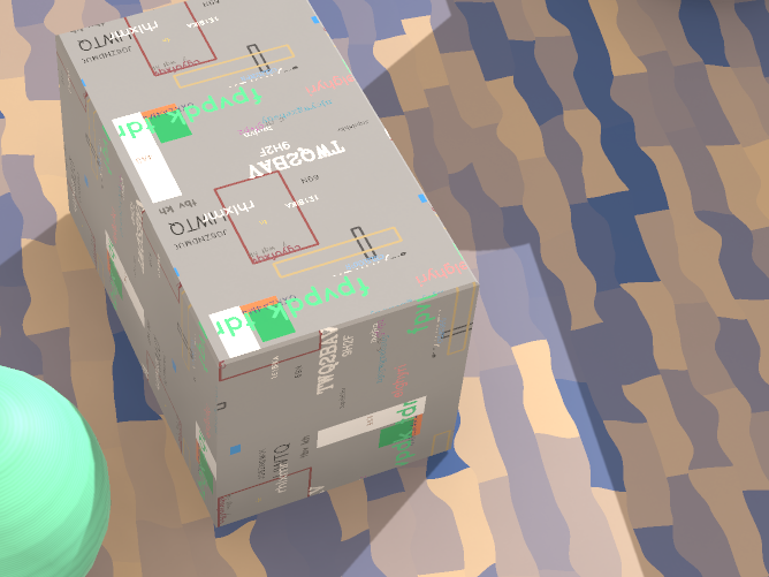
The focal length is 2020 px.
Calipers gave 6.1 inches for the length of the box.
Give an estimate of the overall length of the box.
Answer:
6.1 inches
